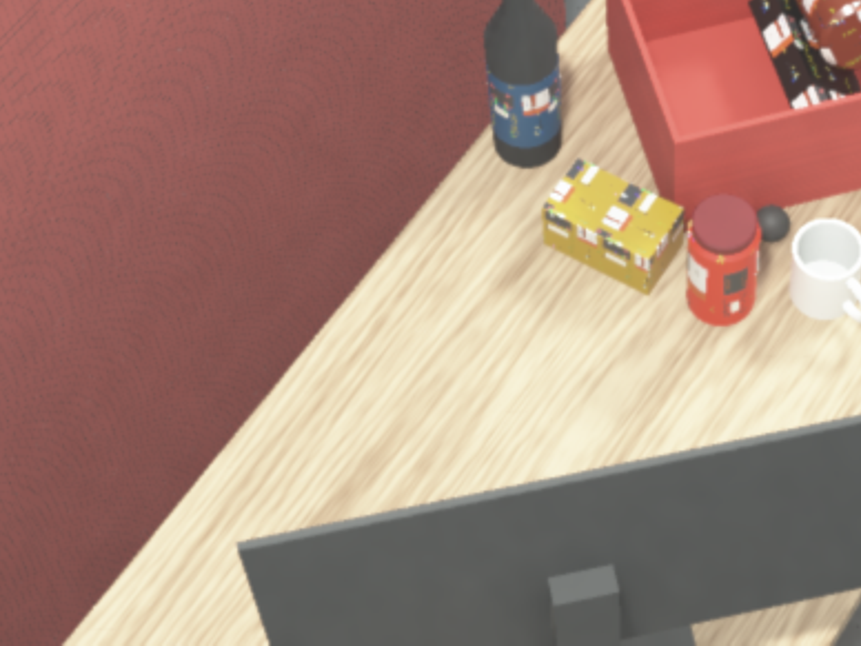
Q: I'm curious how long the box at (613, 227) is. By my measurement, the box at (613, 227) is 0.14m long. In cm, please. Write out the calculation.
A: Real span ≈ 14.0 cm, as given
There's nothing to calculate: the length is 14.0 cm.
